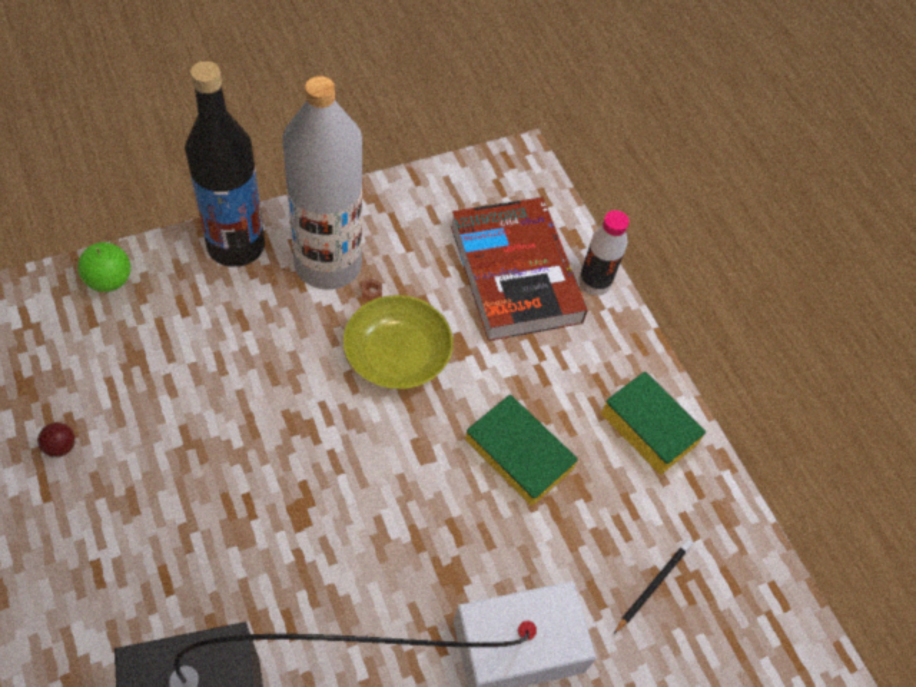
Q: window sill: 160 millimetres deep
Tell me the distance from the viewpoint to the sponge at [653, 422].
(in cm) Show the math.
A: Physical span ≈ 7.6 cm
Edge pixels: (630, 444), (674, 399)
Span in pixels = √((674 − 630)² + (444 − 399)²) = 63 px
Focal length ≈ 990 px
Distance from the camera = focal length × physical span ÷ span in pixels = 990 × 7.6 ÷ 63 = 119.4 cm
